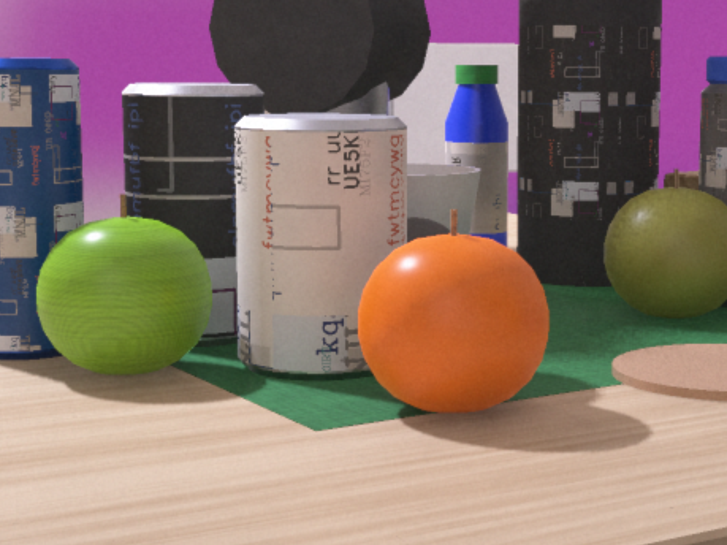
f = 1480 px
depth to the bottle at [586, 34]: 857 mm
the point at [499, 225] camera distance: 1024 mm
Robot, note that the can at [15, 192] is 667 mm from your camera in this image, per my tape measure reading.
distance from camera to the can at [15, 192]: 667 mm
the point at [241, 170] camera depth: 634 mm
